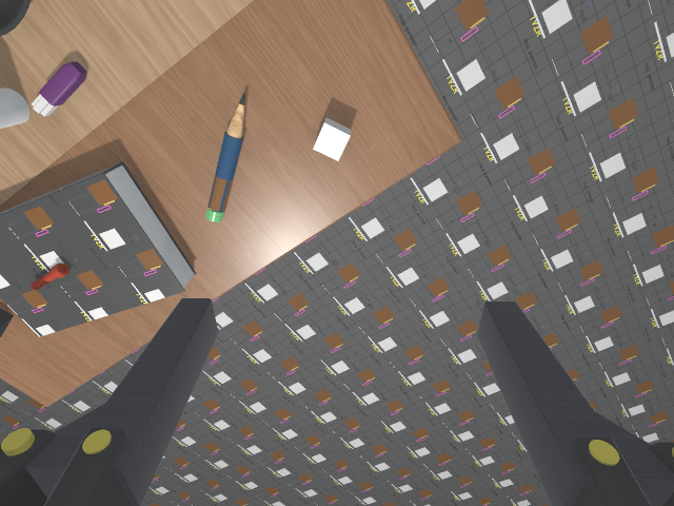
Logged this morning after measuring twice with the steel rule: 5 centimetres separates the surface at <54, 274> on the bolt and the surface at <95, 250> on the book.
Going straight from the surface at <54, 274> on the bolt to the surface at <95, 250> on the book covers 5 centimetres.
